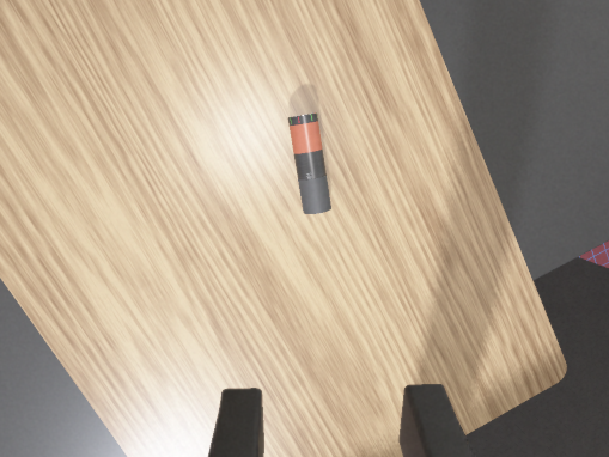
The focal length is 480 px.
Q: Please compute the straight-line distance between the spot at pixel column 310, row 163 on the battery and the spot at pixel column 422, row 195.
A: 99 millimetres
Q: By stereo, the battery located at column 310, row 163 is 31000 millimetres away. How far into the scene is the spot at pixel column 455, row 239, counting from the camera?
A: 391 millimetres
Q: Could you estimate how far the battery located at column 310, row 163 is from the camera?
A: That 31000 millimetres doesn't fit this picture. I'd estimate 336 millimetres.
